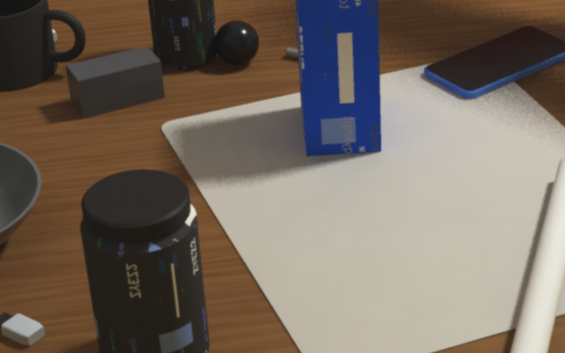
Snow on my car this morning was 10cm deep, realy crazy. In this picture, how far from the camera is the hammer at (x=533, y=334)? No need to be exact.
98cm
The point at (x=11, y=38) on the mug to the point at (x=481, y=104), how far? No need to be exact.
44cm
